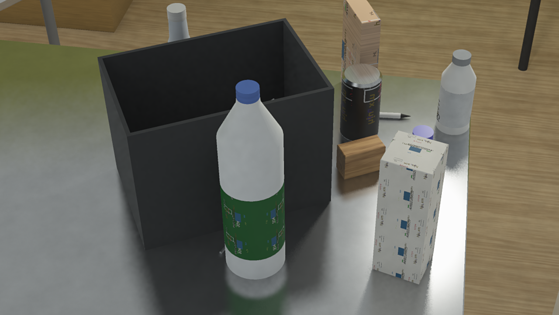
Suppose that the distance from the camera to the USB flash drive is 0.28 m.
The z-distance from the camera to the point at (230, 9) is 3.04 m.
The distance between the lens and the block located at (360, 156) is 1.44 m.
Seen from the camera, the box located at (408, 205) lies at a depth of 1.21 m.
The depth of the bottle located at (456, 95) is 1.49 m.
